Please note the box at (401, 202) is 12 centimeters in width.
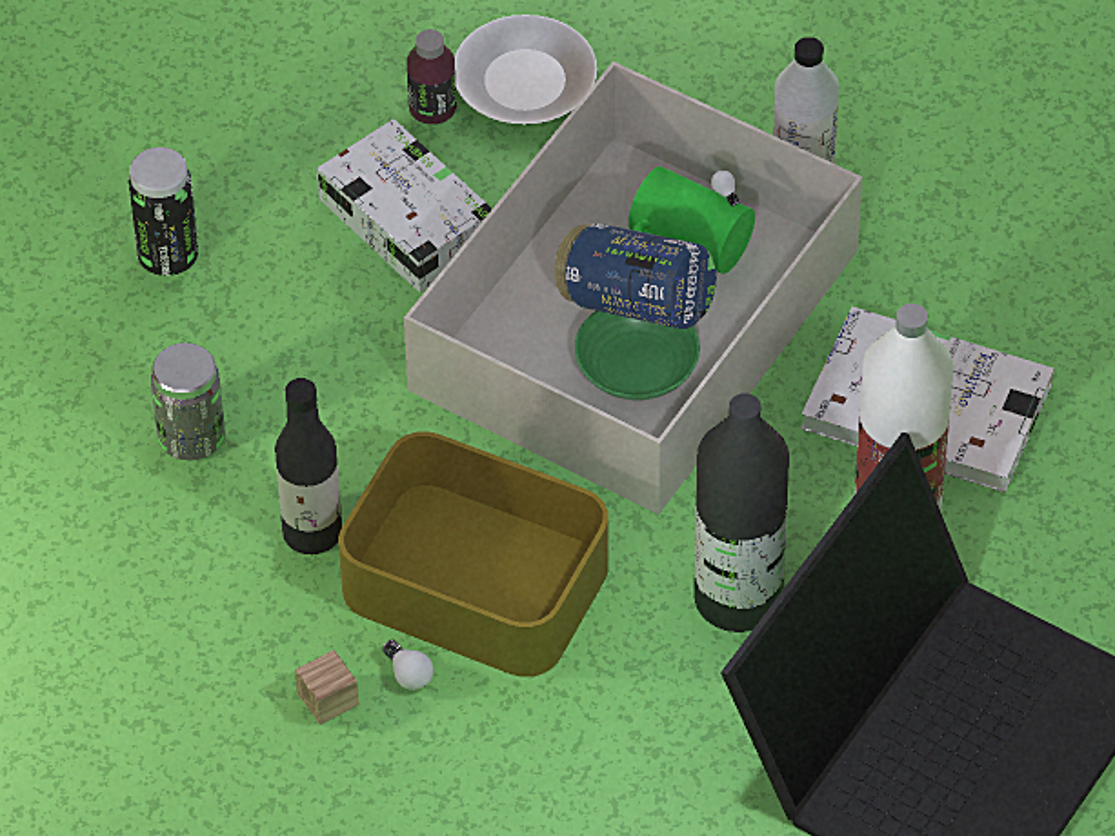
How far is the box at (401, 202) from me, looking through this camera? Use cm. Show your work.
True size ~ 12.0 cm, as given
Opposite edges: (362, 238), (436, 159)
Size in pixels = sqrt((436 - 362)**2 + (238 - 159)**2) = 108 px
Focal length ~ 4950 px
Distance = focal length * true size / size in pixels = 4950 * 12.0 / 108 = 550.0 cm
